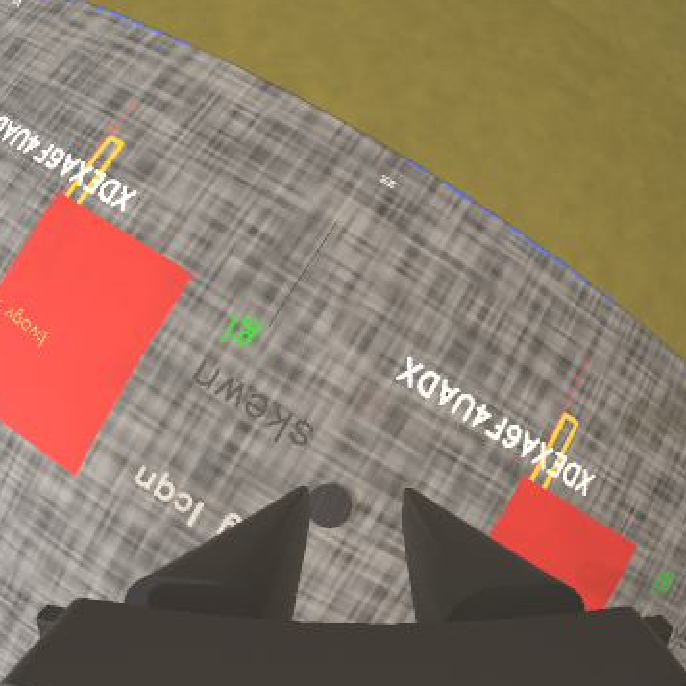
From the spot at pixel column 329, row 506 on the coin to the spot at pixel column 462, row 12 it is 124.7 cm.
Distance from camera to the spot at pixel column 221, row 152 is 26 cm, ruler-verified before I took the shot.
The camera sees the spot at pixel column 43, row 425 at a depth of 23.3 cm.
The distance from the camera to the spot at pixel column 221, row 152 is 26 cm.
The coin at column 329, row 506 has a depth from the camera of 24.2 cm.
